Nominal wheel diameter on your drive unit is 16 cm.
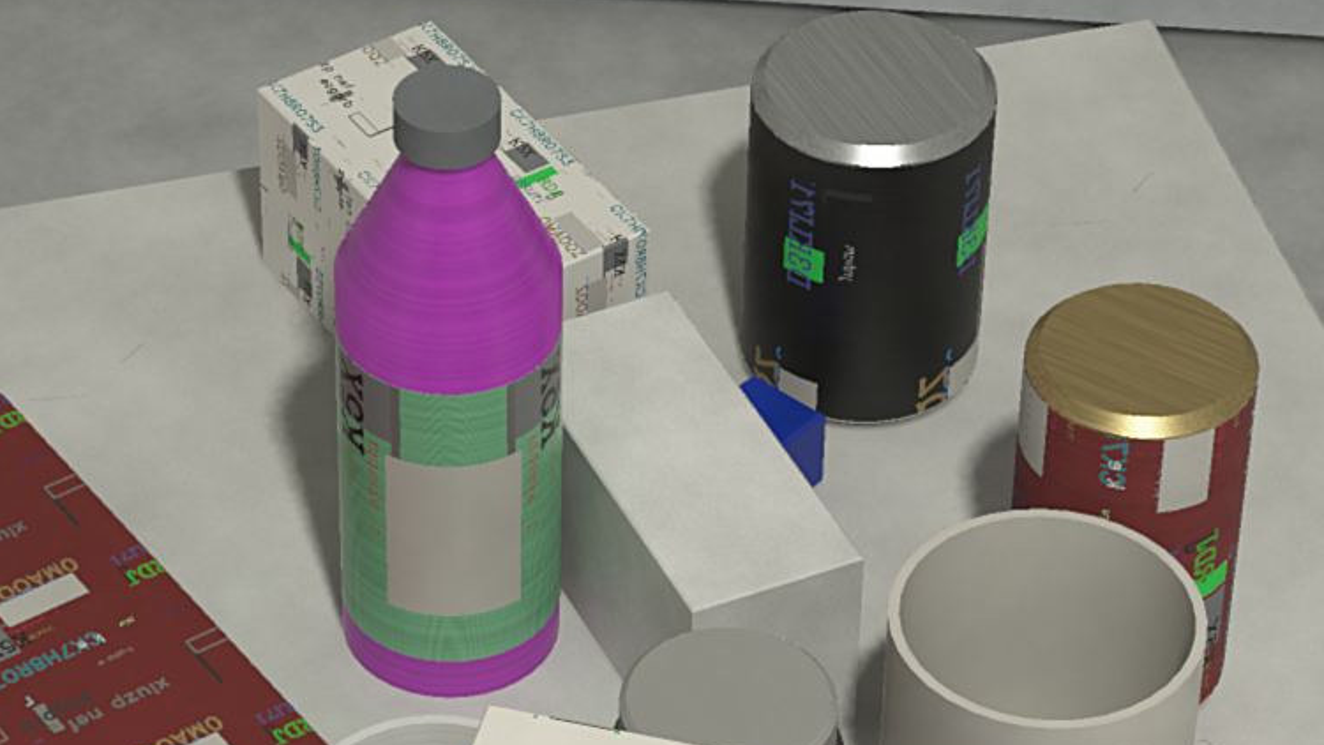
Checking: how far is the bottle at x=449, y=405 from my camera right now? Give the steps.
Actual span ~ 6.4 cm
Edges: (336, 381), (562, 381)
Span in the image = 562 - 336 = 226 px
Focal length ~ 5720 px
Depth = focal length * actual span / span in the image = 5720 * 6.4 / 226 = 162.0 cm
